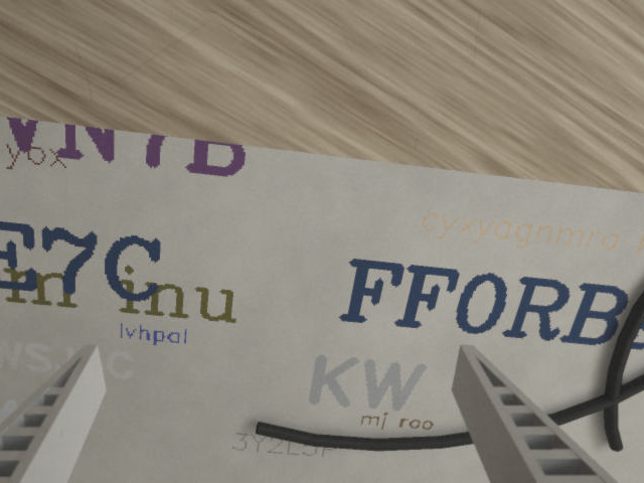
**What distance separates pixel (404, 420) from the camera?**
around 235 mm

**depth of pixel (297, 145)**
around 184 mm

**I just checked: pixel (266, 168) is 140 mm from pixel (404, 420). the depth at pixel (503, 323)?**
around 229 mm

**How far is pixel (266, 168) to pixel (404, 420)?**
140 mm

